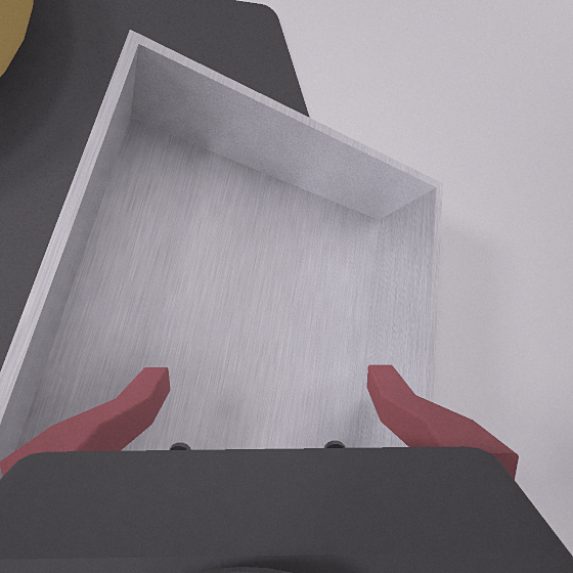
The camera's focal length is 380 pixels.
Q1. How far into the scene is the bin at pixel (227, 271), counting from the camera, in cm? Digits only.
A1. 21.9

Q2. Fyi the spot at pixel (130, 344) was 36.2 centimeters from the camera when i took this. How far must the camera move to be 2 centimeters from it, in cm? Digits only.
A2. 34.2

